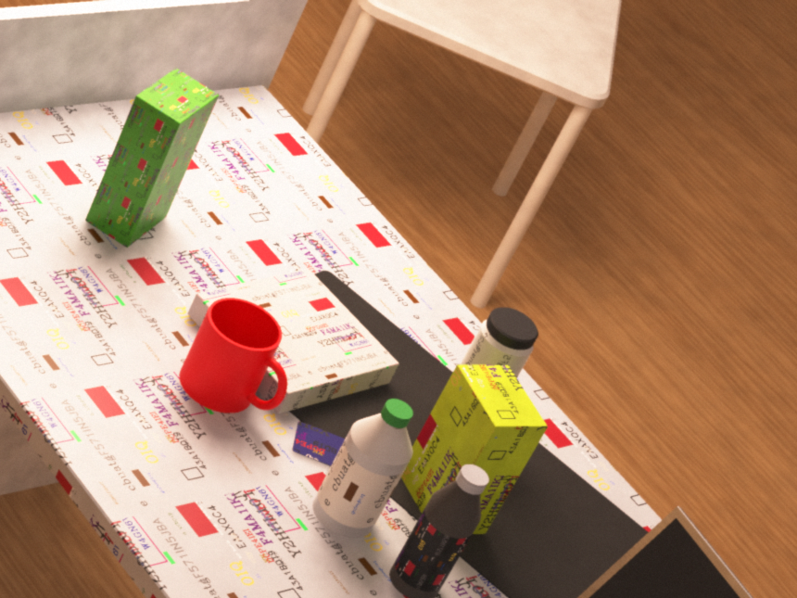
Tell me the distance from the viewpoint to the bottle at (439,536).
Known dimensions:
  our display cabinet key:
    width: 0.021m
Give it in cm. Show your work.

True span ~ 5.4 cm
Opposite edges: (418, 518), (465, 545)
Apparent span = sqrt((465 - 418)**2 + (545 - 518)**2) = 54 px
Focal length ~ 2560 px
Distance = focal length * true span / apparent span = 2560 * 5.4 / 54 = 256.0 cm
